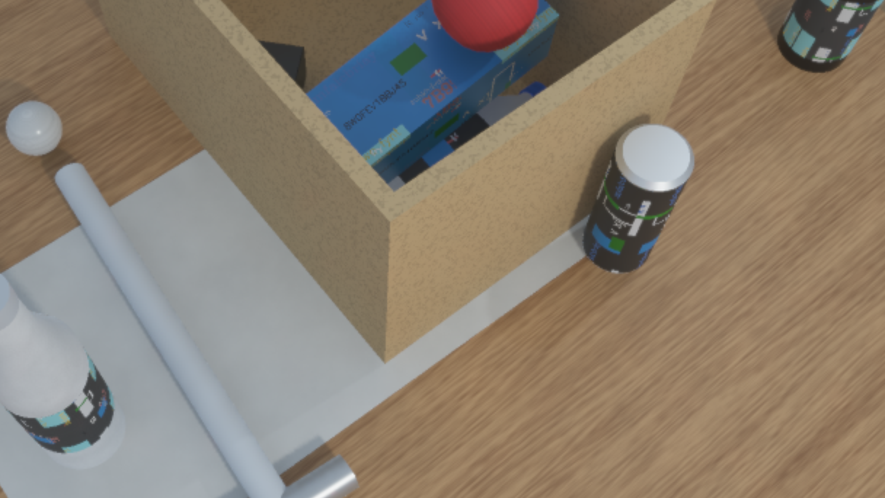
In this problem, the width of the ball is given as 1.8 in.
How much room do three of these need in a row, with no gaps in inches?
5.4 in.

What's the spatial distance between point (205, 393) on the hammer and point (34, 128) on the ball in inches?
About 11.2 in.

